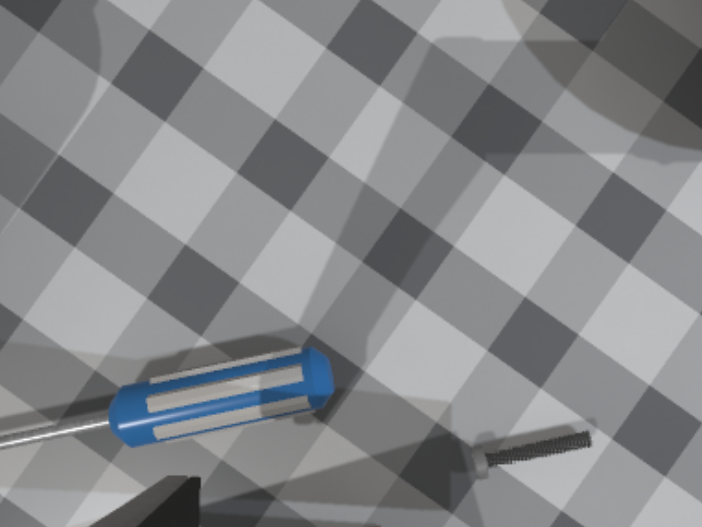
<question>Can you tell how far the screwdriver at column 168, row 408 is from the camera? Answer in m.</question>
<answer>roughly 0.176 m</answer>
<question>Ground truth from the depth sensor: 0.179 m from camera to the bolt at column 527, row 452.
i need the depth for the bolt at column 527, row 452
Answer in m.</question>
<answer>0.179 m</answer>
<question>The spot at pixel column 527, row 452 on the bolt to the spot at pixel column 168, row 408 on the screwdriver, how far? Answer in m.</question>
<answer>roughly 0.08 m</answer>
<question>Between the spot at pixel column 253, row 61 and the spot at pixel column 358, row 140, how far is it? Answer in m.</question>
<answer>roughly 0.031 m</answer>
